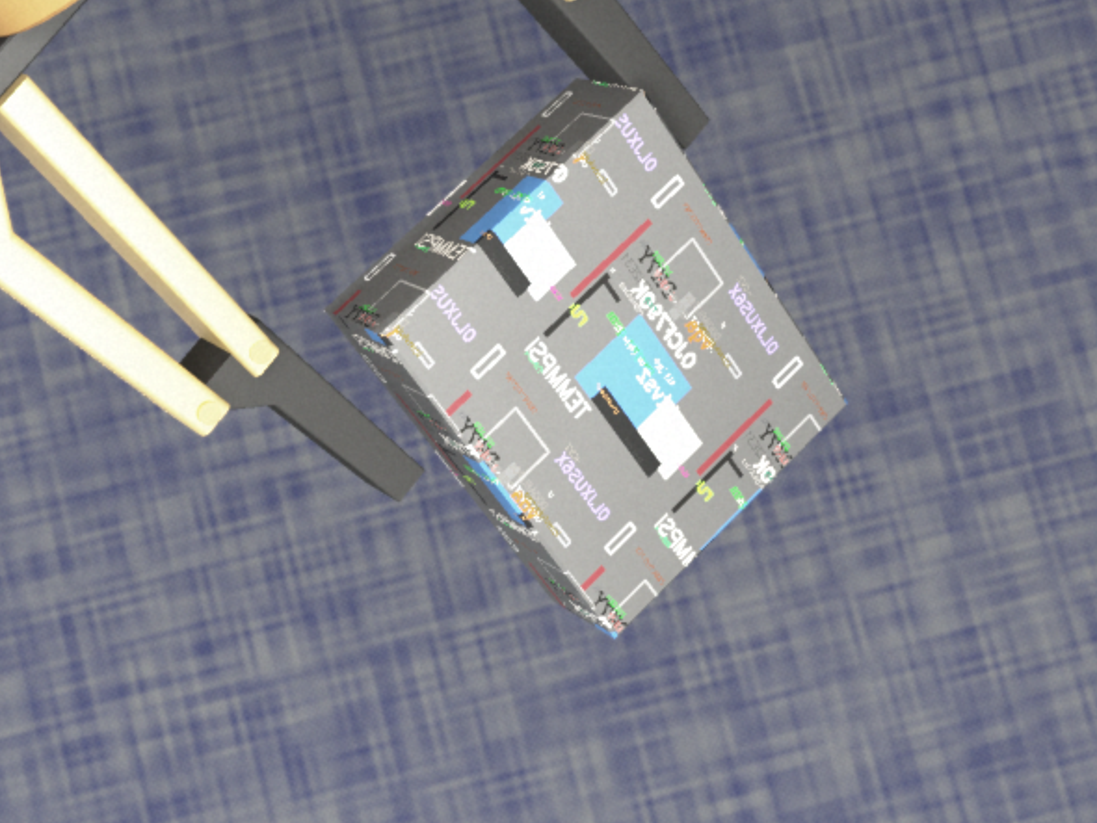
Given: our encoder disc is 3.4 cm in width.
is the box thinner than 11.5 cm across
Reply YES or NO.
YES.
